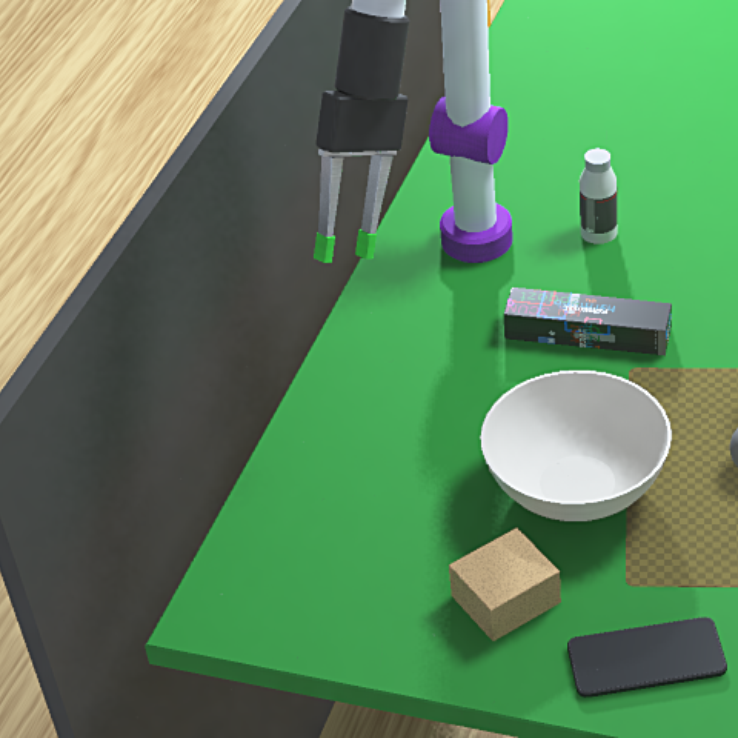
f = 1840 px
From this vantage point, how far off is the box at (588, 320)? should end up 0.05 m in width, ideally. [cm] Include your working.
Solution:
Actual span ≈ 5.9 cm
Endpoints: (584, 347), (590, 295)
Span in pixels = √((590 - 584)² + (347 - 295)²) = 52 px
Distance = focal length · actual span / span in pixels = 1840 · 5.9 / 52 = 208.8 cm
